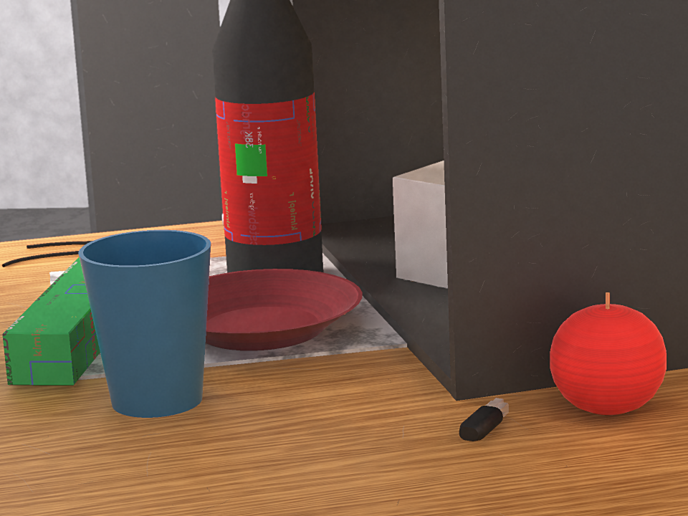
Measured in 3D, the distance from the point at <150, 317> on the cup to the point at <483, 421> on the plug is 219 mm.
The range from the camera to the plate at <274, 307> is 1366 mm.
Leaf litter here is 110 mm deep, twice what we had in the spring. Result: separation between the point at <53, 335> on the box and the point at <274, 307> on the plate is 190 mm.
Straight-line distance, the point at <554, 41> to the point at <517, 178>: 84 mm.
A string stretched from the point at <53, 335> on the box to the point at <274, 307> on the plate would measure 190 mm.
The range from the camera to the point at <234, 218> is 1336 mm.
